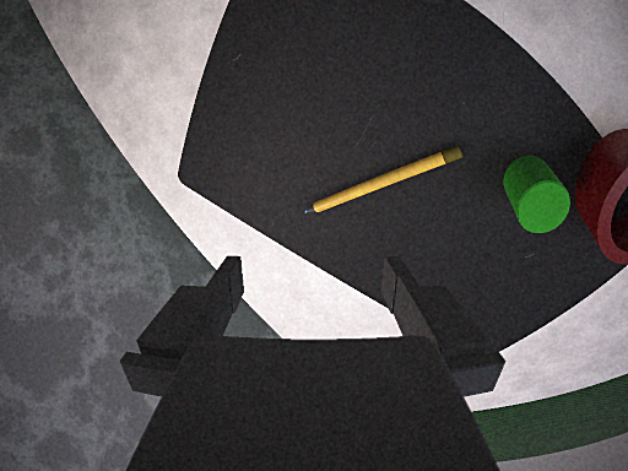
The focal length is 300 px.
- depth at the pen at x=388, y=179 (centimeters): 24
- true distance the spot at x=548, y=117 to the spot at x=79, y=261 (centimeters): 56
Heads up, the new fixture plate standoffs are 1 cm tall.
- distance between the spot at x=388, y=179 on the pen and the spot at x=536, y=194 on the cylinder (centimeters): 12
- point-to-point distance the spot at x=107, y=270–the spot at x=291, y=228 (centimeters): 30
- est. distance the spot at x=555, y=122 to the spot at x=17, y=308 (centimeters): 60
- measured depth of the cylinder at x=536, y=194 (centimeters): 17
